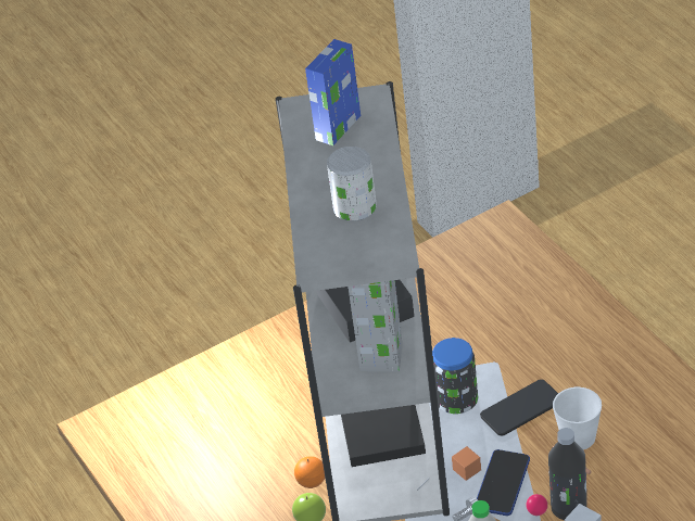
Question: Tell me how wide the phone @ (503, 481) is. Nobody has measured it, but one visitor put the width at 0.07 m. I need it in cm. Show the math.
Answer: Distance from the camera ~ 375.6 cm
Edge pixels: (485, 476), (520, 487)
Apparent span = sqrt((520 - 485)**2 + (487 - 476)**2) = 37 px
Focal length ~ 2020 px
True span = distance from the camera * apparent span / focal length = 375.6 * 37 / 2020 = 6.9 cm
